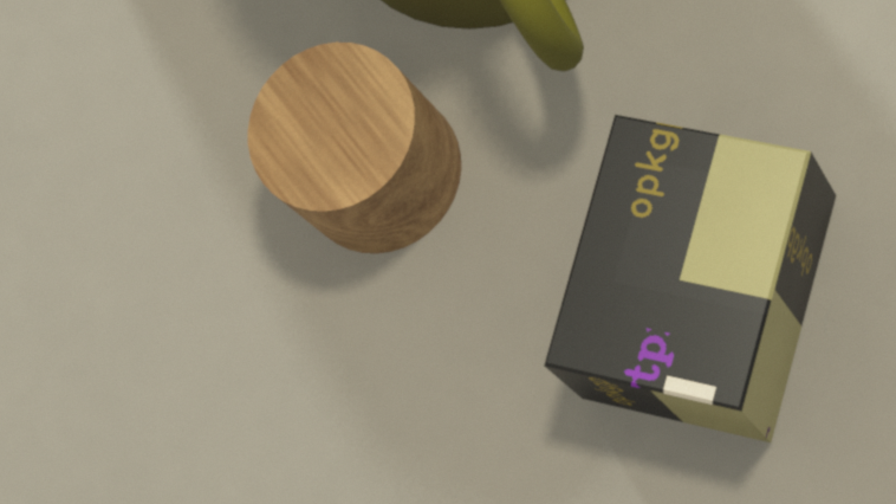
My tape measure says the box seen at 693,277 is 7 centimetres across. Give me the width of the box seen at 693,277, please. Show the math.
Real size ~ 7.0 cm, as given
There's nothing to calculate: the width is 7.0 cm.
